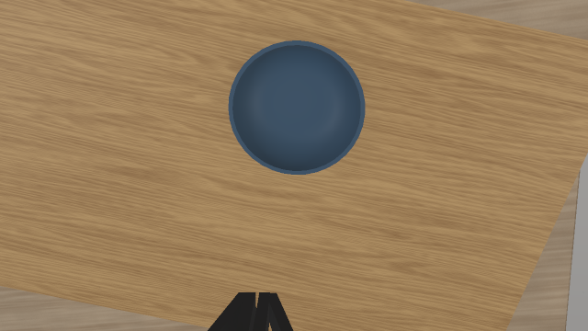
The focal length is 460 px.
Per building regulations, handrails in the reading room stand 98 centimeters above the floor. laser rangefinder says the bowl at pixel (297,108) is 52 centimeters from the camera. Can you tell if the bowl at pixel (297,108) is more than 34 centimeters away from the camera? Yep.
